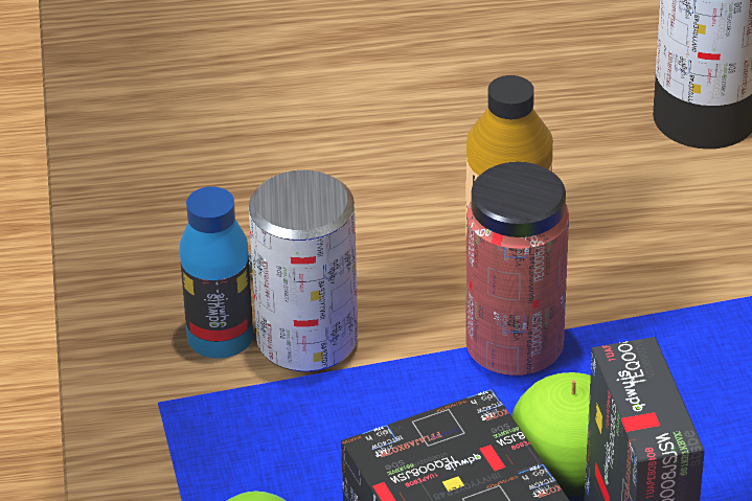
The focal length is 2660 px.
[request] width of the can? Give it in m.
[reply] Somewhere near 0.06 m.
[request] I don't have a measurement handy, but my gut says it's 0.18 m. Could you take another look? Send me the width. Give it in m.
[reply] About 0.06 m across.
